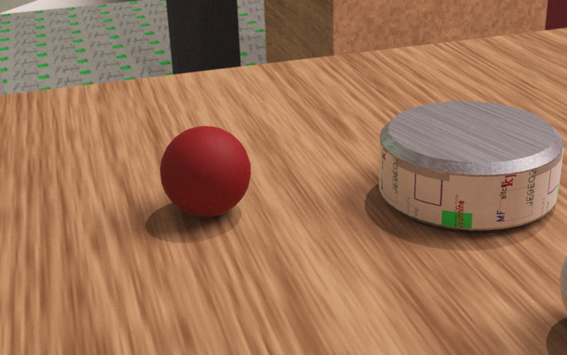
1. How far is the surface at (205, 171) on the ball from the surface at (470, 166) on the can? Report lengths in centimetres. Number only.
11.6
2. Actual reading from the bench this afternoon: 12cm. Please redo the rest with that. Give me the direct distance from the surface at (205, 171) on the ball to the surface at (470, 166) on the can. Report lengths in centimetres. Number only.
12
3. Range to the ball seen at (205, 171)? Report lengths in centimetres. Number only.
38.4
